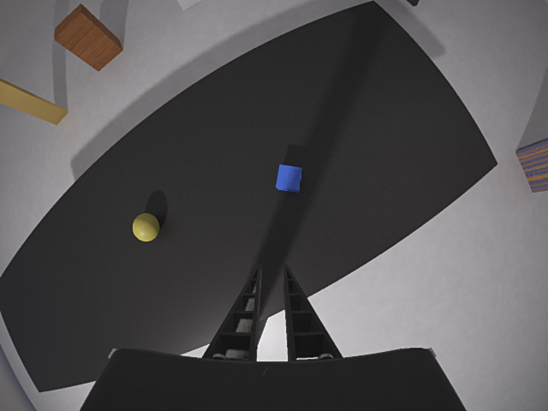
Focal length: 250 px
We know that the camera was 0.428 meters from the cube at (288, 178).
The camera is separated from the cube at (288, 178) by 0.428 meters.
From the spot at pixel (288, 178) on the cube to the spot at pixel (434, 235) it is 1.205 meters.
